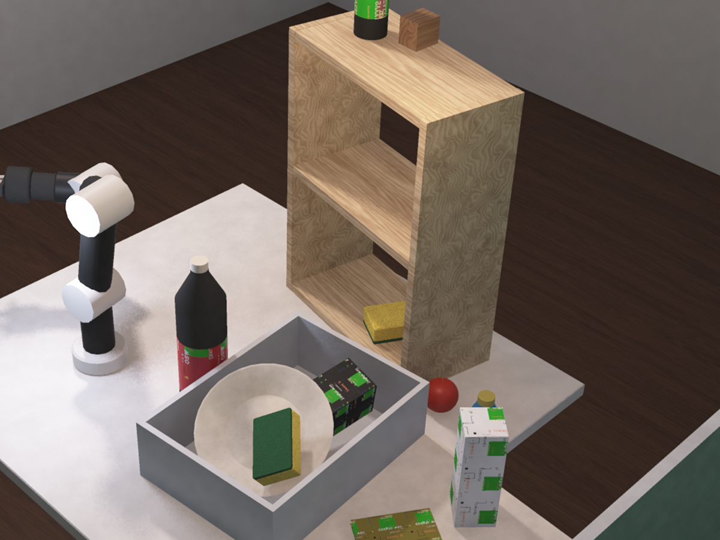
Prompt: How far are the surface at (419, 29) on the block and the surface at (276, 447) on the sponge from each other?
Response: about 0.75 metres

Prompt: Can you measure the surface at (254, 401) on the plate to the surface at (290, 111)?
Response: about 0.56 metres

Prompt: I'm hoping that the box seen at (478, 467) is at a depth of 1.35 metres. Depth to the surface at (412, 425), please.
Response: about 2.2 metres

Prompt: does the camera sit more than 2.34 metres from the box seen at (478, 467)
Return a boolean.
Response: false

